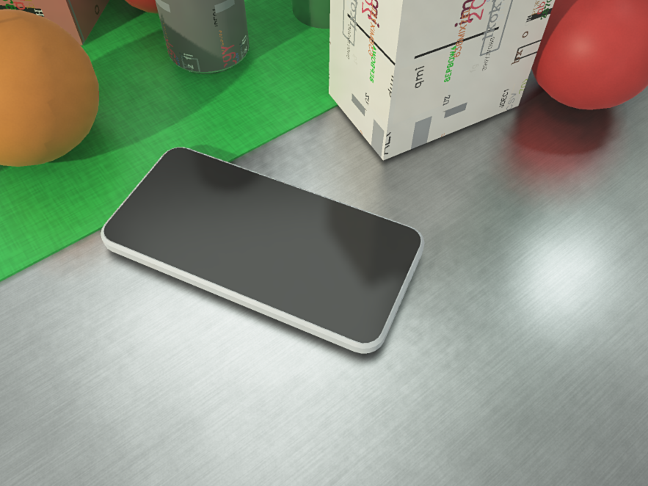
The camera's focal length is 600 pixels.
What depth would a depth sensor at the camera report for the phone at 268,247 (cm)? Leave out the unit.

29.8

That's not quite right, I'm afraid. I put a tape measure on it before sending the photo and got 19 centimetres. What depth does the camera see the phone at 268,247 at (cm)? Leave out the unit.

19

